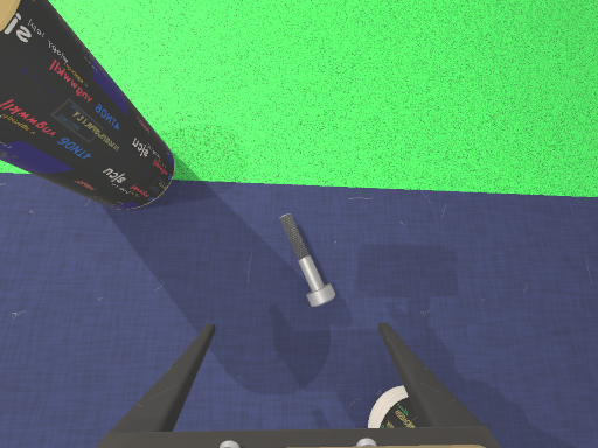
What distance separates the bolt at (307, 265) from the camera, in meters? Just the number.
0.163
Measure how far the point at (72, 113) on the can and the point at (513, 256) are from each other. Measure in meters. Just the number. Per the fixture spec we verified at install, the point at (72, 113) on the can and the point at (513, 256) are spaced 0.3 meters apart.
0.3
